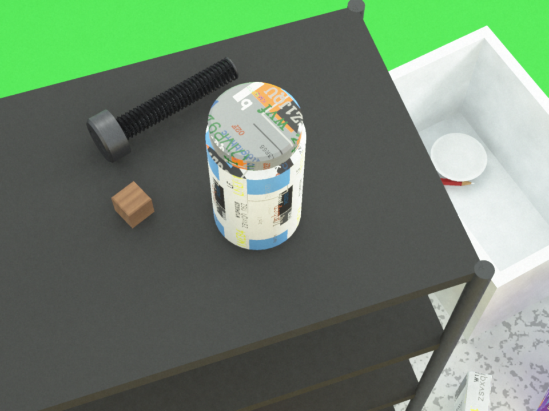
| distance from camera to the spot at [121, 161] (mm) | 715 |
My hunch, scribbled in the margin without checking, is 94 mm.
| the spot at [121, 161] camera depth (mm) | 715 |
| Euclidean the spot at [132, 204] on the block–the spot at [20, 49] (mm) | 1835 |
